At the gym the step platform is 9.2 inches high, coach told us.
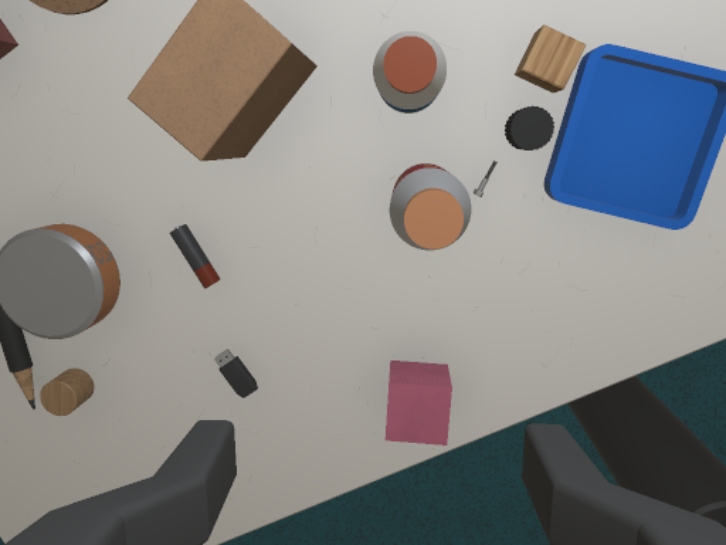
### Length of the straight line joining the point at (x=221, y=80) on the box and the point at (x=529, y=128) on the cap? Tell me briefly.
I'd say 8 inches.

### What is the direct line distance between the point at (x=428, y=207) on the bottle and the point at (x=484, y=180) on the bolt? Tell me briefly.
About 5.7 inches.

